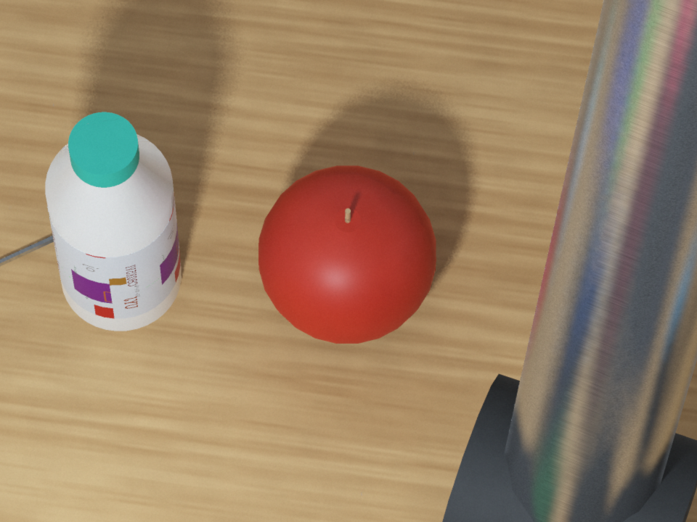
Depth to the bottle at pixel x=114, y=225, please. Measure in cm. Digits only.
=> 147.5
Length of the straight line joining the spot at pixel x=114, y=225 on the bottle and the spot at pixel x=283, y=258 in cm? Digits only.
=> 8.6
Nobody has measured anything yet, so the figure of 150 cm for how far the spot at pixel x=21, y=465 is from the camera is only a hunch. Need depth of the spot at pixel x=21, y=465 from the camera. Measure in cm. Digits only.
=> 154.4
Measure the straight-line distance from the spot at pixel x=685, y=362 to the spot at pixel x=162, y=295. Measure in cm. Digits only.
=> 34.8
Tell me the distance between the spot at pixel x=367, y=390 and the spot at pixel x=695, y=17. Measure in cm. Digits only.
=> 48.9
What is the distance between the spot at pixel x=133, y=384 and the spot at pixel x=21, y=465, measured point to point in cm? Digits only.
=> 6.4
